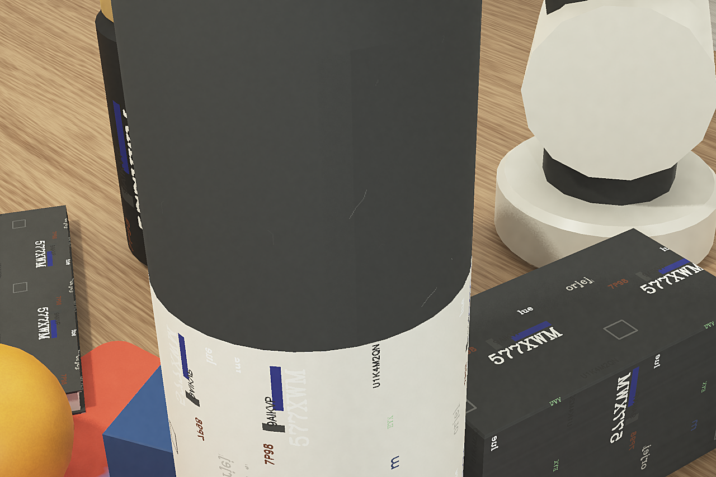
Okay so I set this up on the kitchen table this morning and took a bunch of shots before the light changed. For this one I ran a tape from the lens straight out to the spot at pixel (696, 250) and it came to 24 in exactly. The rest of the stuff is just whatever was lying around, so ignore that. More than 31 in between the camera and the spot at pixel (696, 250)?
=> No.
